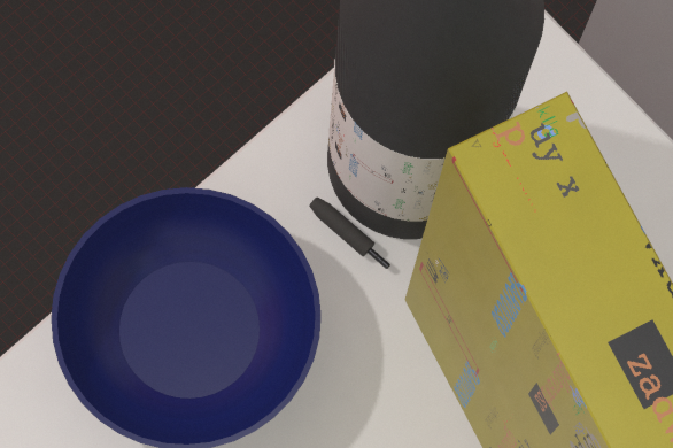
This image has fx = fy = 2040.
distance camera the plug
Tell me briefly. Its depth is about 107.7 cm.
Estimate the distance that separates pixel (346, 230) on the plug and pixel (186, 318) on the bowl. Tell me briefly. That's roughly 9.6 cm.
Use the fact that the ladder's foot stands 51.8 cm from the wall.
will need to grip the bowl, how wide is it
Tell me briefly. 13.5 cm or so.
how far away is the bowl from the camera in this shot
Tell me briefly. I'd say 106.5 cm.
